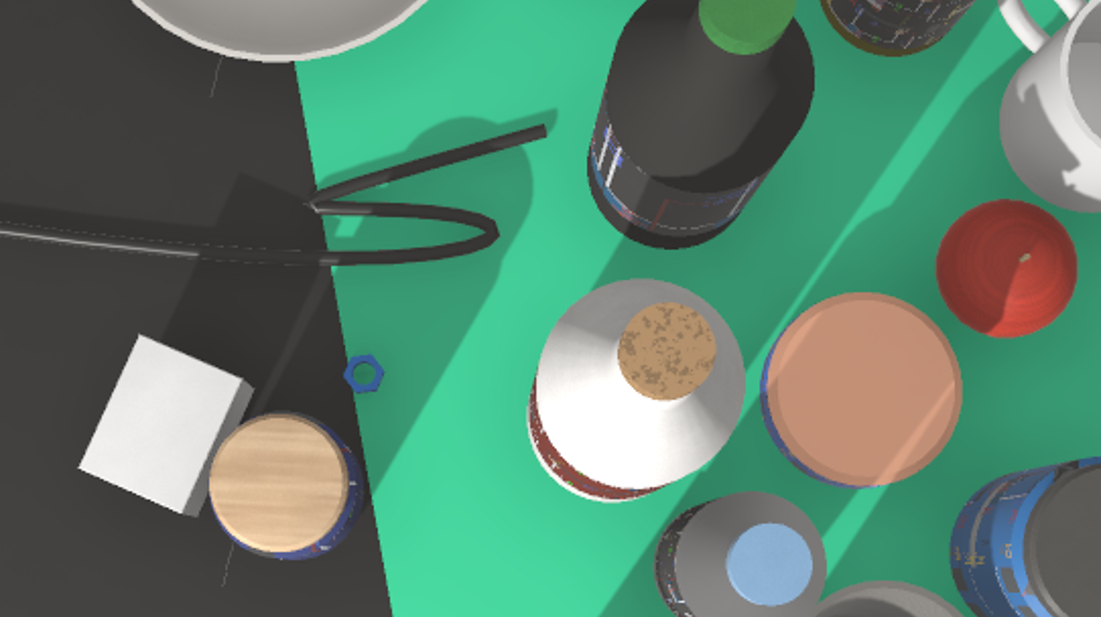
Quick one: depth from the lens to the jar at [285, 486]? Roughly 91.2 centimeters.
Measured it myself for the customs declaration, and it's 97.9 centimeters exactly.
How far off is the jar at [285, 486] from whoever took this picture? 97.9 centimeters.
